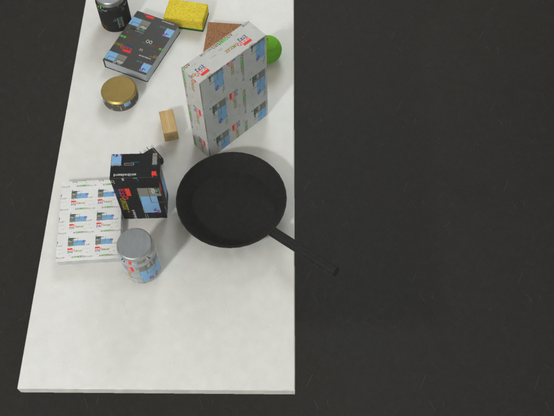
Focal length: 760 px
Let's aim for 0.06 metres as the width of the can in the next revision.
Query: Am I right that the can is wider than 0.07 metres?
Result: Yes
